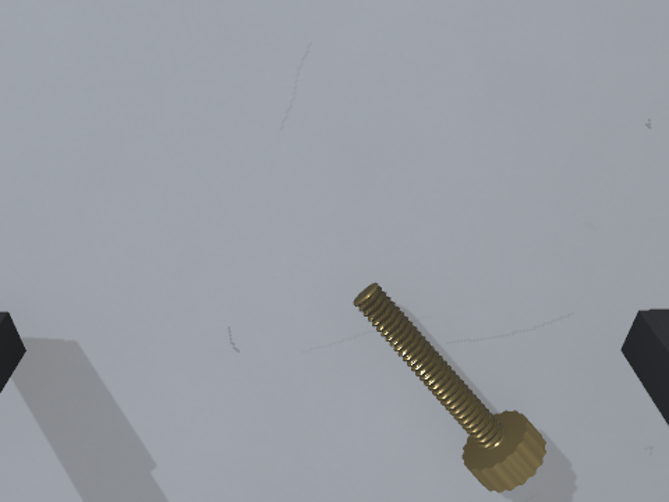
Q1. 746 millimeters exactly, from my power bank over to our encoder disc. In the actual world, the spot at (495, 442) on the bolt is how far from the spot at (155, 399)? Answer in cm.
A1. 6.3

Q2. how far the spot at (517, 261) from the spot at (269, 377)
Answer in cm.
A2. 5.4

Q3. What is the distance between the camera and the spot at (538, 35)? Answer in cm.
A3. 10.5

